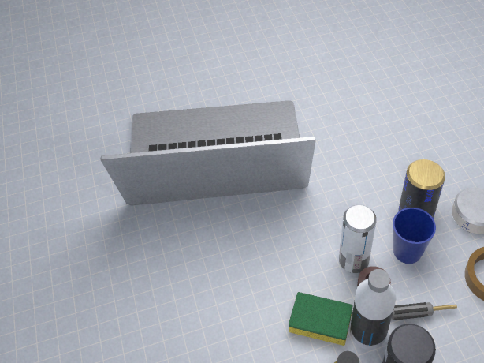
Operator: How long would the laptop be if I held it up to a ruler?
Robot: That's around 33.3cm.
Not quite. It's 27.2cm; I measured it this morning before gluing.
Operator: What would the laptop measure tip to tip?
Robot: It's 27.2cm long.
